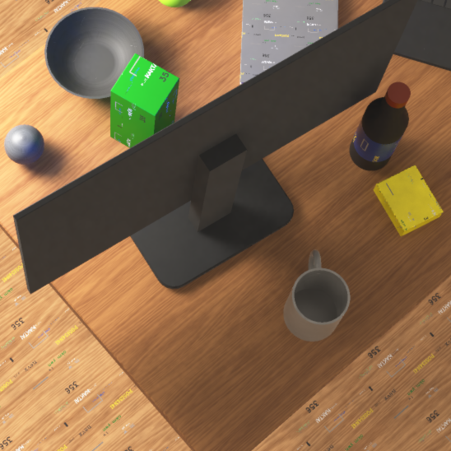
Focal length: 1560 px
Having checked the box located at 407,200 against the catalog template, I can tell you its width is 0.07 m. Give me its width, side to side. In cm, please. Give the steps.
Real size ~ 7.0 cm (given)
Answer: 7.0 cm
